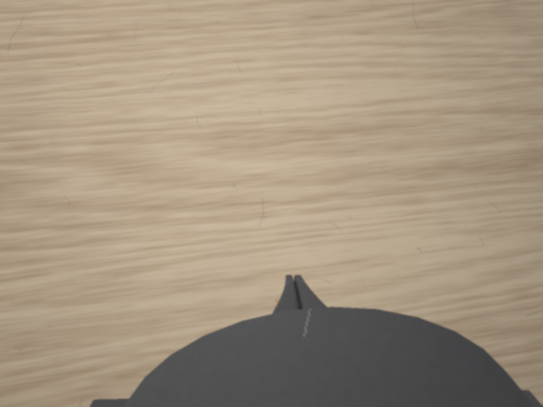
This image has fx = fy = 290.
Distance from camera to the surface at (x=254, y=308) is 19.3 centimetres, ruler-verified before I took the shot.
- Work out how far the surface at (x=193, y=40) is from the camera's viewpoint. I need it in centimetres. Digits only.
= 26.6
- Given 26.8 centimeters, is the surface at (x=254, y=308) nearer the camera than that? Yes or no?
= Yes
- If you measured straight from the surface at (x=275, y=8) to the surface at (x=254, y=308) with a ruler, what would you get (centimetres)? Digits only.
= 27.8
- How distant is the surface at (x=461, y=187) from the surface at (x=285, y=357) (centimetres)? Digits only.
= 24.4
